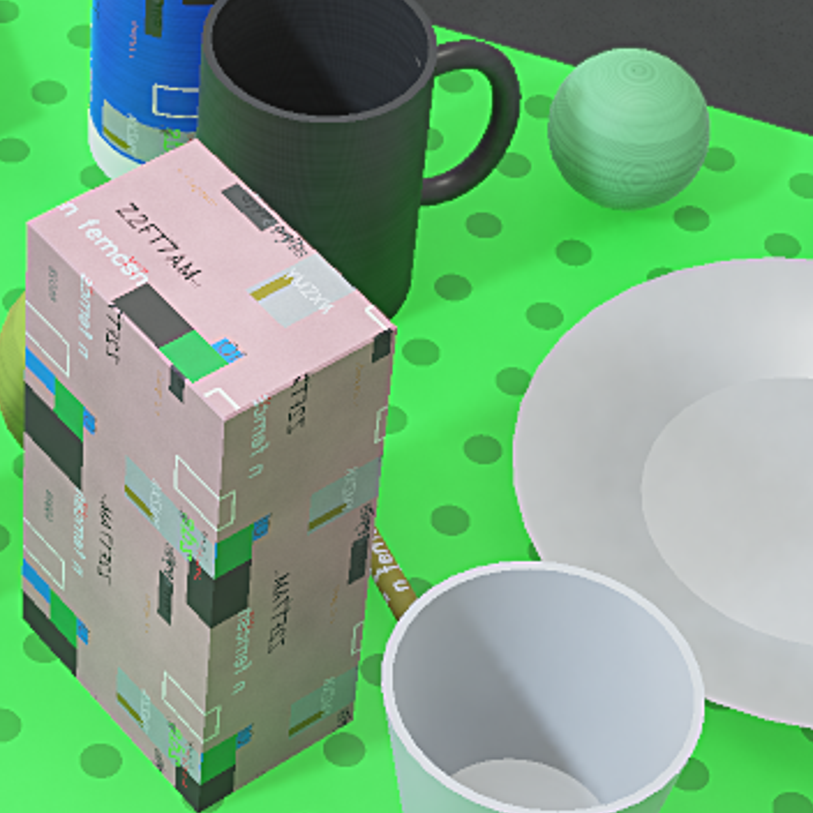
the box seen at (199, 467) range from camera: 39 inches
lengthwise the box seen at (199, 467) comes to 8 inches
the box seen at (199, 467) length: 8 inches
